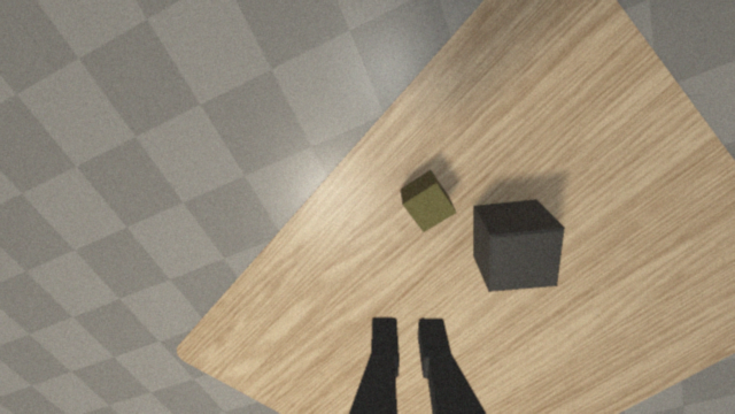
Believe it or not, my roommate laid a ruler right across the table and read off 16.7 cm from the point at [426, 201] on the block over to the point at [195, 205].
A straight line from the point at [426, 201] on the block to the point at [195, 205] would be 16.7 cm long.
